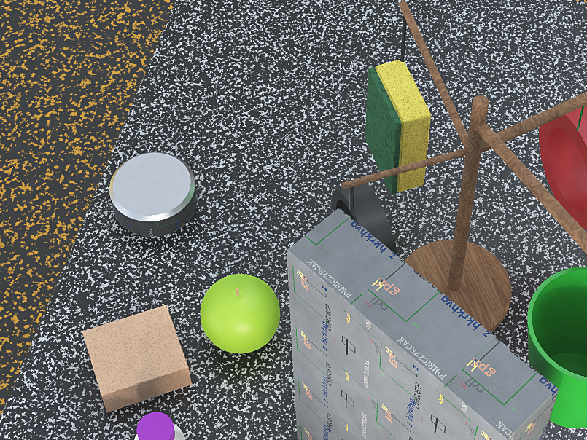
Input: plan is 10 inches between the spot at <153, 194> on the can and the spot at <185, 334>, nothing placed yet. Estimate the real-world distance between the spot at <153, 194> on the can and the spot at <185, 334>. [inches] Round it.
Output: 6 inches
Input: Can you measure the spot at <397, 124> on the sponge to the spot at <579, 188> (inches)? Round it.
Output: 7 inches
